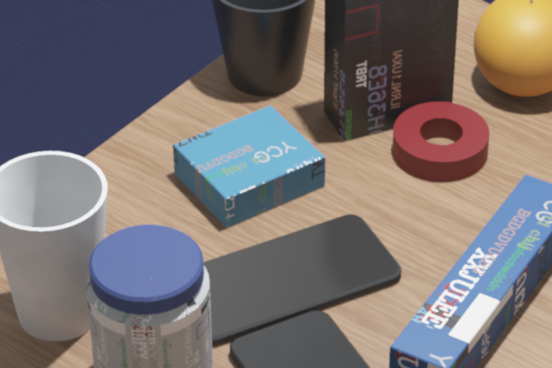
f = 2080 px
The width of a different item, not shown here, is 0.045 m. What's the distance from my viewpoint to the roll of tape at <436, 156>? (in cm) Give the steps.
True size ≈ 7.0 cm
Endpoints: (392, 141), (488, 141)
Size in the image = 488 - 392 = 96 px
Distance from the camera = focal length × true size / size in the image = 2080 × 7.0 / 96 = 151.7 cm
